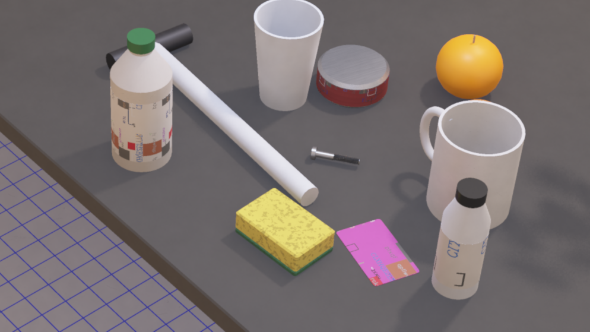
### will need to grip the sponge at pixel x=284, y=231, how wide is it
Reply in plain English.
The physical width of the sponge at pixel x=284, y=231 comes out to 0.06 m.

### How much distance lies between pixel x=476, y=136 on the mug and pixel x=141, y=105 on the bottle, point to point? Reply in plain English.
The 3D distance between pixel x=476, y=136 on the mug and pixel x=141, y=105 on the bottle comes to 0.37 m.

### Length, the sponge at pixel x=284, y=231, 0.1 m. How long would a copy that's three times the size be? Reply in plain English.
That comes to 0.3 m.

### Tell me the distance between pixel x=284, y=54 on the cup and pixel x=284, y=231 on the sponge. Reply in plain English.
Going straight from pixel x=284, y=54 on the cup to pixel x=284, y=231 on the sponge covers 0.24 m.

